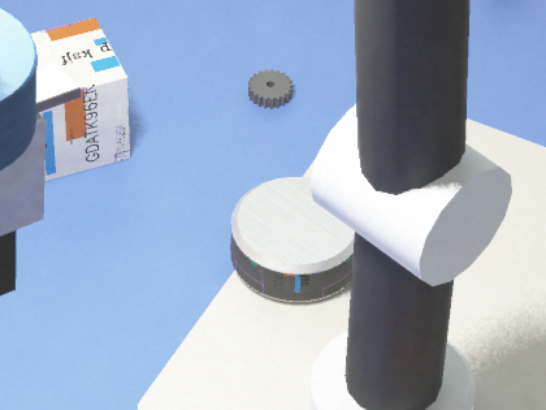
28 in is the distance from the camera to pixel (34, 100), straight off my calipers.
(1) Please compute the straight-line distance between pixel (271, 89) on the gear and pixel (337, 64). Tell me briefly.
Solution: 1.8 in
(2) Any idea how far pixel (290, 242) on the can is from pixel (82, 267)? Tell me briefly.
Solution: 4.1 in
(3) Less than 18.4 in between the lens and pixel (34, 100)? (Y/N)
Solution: N
